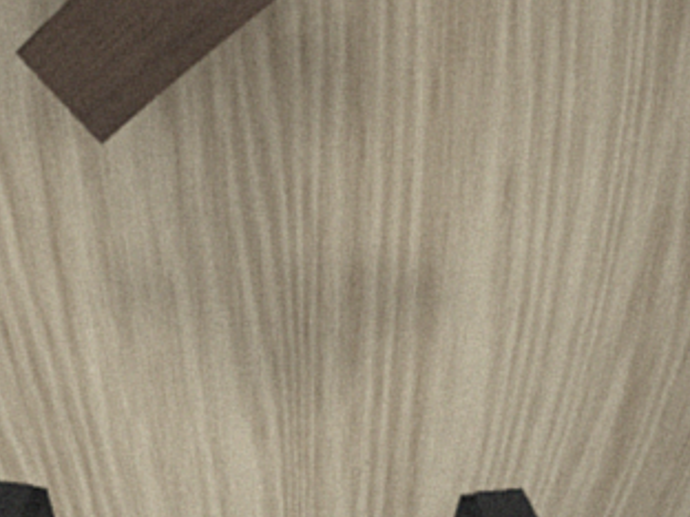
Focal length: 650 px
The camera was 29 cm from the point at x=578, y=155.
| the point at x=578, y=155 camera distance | 29 cm. |
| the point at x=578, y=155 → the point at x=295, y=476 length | 23 cm. |
